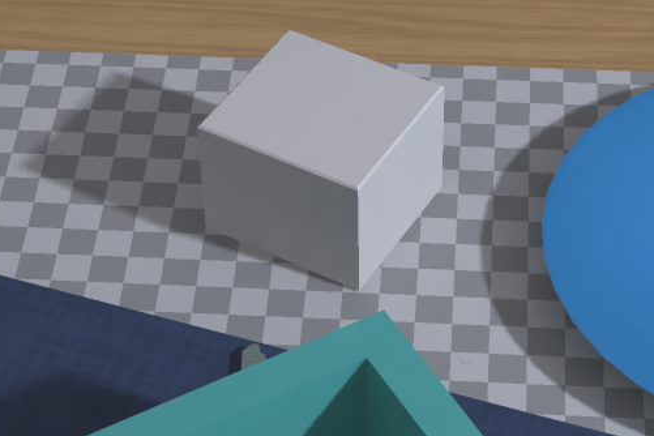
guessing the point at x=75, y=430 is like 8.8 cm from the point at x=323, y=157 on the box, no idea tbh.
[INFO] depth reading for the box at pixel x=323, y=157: 68.5 cm.
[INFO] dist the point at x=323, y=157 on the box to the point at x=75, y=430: 12 cm.
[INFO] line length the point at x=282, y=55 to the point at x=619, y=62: 105.2 cm.
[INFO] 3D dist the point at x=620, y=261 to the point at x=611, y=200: 2.8 cm.
